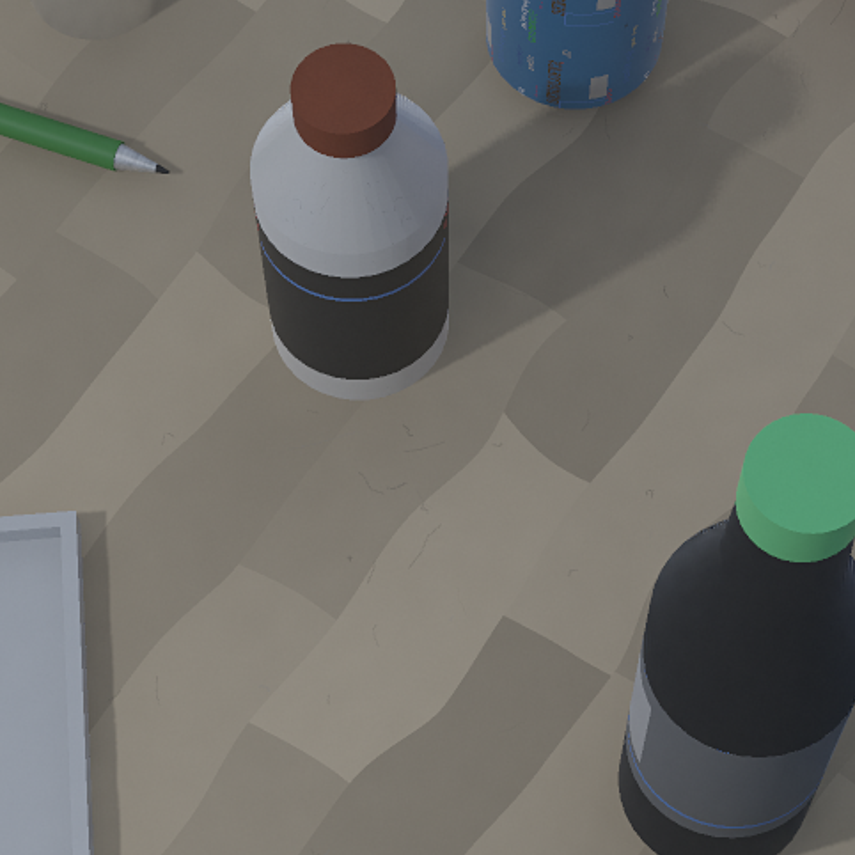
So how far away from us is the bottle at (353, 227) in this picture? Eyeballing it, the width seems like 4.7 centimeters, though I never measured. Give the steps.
Physical span ≈ 5.7 cm
Edge pixels: (256, 220), (447, 220)
Span in pixels = 447 − 256 = 191 px
Focal length ≈ 2570 px
Depth = focal length × physical span / span in pixels = 2570 × 5.7 / 191 = 76.7 cm
